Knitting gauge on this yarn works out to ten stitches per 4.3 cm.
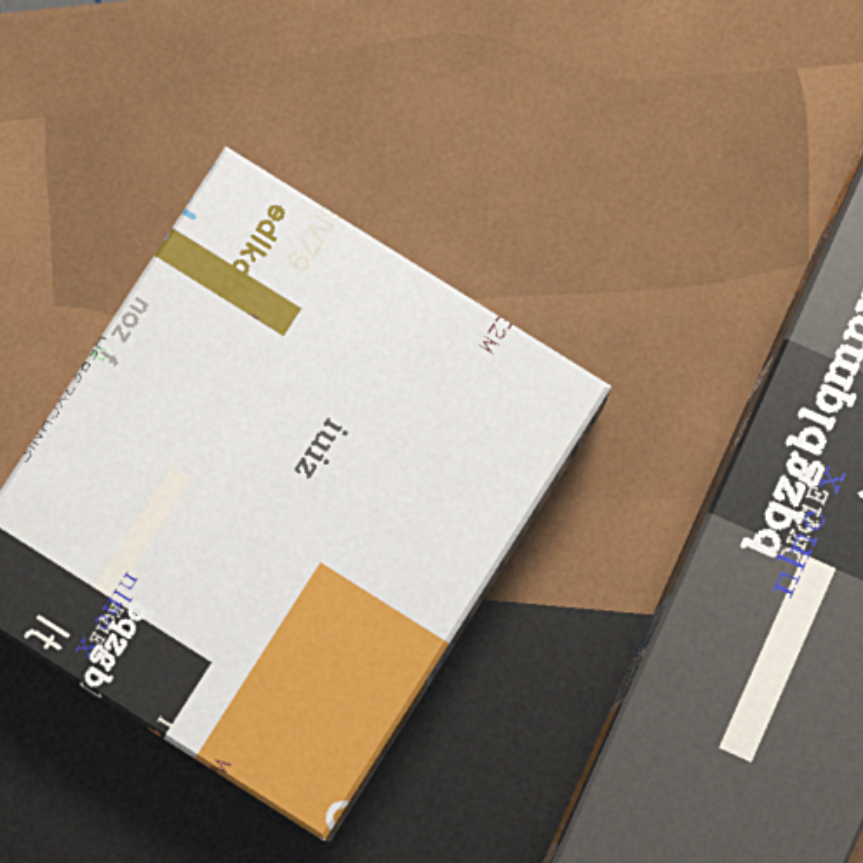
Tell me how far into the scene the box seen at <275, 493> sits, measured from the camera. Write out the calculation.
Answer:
Actual size ≈ 7.5 cm
Endpoints: (81, 367), (470, 615)
Size in the image = sqrt((470 - 81)^2 + (615 - 367)^2) = 461 px
Focal length ≈ 2810 px
Depth = focal length * actual size / size in the image = 2810 * 7.5 / 461 = 45.7 cm
